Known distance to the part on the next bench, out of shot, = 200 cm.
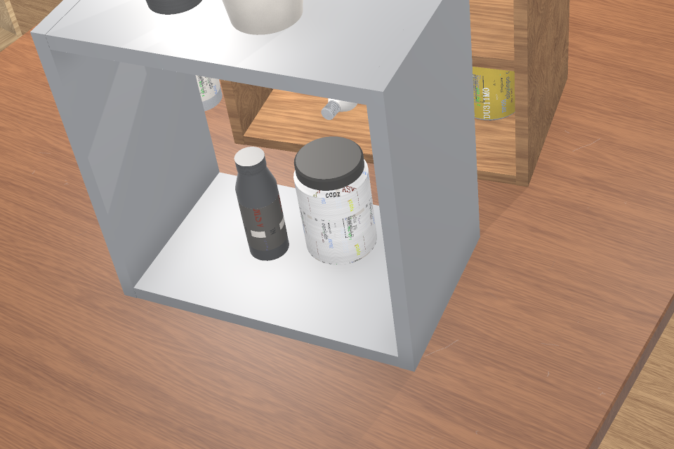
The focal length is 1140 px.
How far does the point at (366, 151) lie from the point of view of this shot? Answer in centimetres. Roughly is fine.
130 cm

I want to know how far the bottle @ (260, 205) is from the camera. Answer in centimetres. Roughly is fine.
113 cm

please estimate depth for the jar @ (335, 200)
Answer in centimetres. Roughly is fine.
110 cm

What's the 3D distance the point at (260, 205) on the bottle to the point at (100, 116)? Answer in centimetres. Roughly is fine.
18 cm

